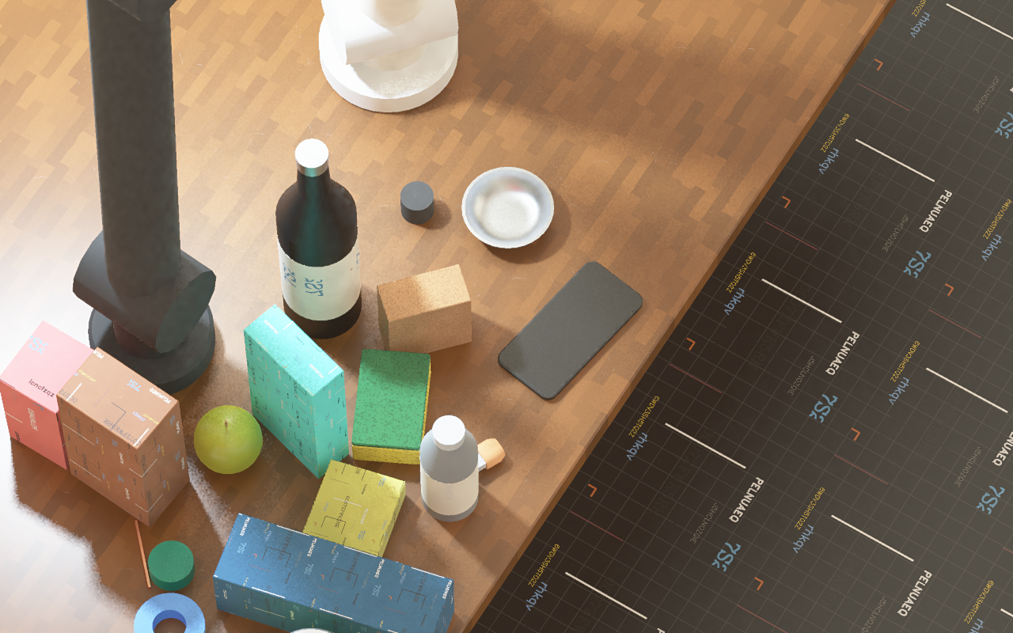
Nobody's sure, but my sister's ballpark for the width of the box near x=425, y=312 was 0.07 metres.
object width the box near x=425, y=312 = 0.09 metres
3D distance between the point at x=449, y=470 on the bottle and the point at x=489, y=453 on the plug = 0.11 metres
